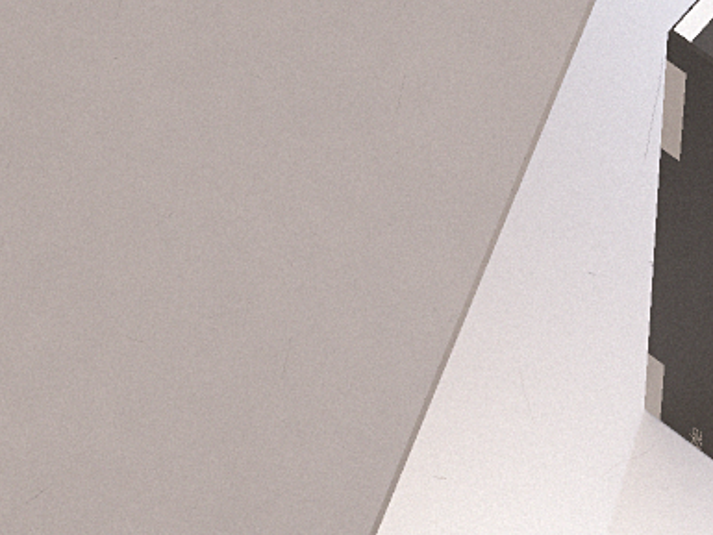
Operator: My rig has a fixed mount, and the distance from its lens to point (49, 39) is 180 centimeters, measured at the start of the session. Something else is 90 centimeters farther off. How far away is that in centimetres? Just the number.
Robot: 270
